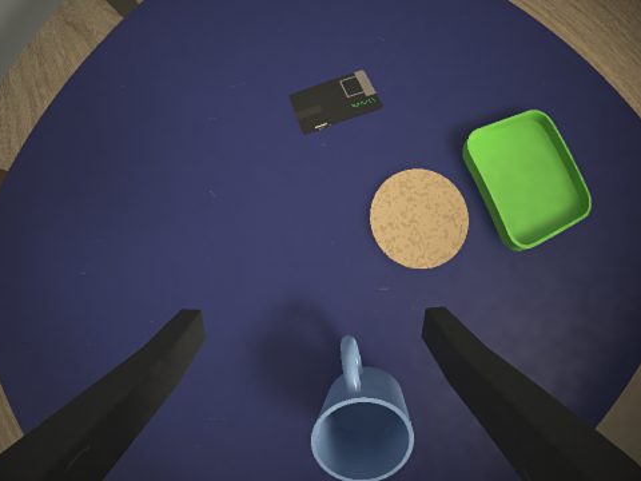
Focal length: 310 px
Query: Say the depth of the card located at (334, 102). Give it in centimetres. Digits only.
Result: 30
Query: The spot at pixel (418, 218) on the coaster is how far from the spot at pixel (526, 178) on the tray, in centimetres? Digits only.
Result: 12.3
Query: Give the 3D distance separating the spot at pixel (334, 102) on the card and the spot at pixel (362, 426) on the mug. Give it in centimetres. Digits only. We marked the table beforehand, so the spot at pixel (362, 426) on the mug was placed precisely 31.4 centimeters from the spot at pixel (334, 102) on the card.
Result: 31.4
